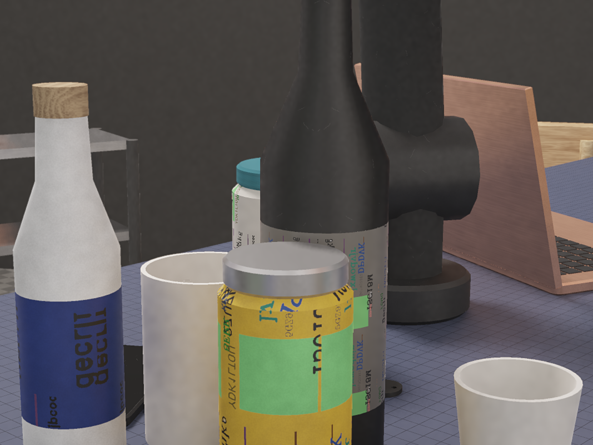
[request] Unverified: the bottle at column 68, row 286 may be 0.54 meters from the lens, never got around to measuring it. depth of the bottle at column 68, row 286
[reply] Approximately 0.608 meters.
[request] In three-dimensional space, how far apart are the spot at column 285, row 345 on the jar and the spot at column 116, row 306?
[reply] Approximately 0.123 meters.
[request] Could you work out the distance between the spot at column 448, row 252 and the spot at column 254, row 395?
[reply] Approximately 0.655 meters.
